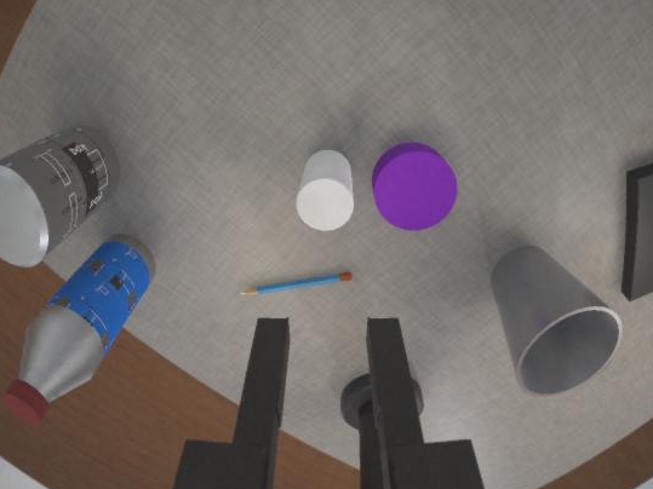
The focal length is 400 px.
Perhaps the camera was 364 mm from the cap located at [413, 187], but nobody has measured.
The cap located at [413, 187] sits 272 mm from the camera.
